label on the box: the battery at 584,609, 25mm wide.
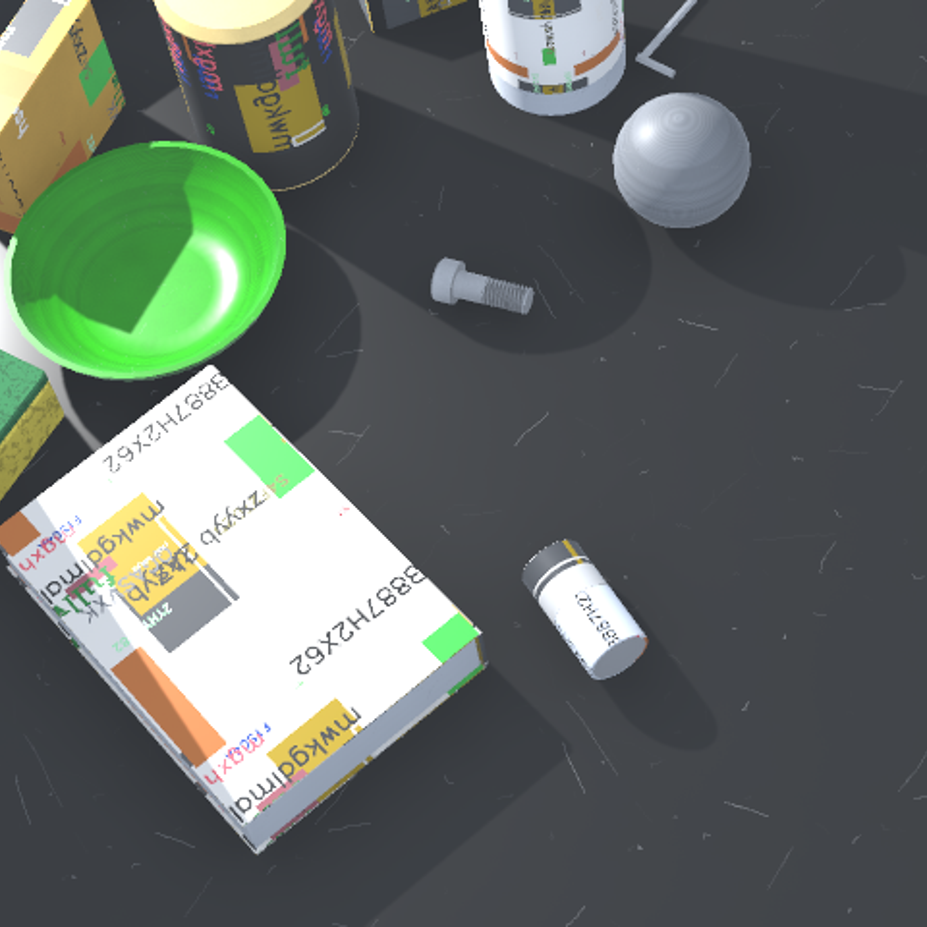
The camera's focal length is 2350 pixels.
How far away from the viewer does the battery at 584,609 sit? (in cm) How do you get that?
Physical size ≈ 2.5 cm (as stated)
Endpoints: (558, 628), (611, 589)
Apparent size = √((611 − 558)² + (628 − 589)²) = 66 px
Depth = focal length × physical size / apparent size = 2350 × 2.5 / 66 = 89.0 cm
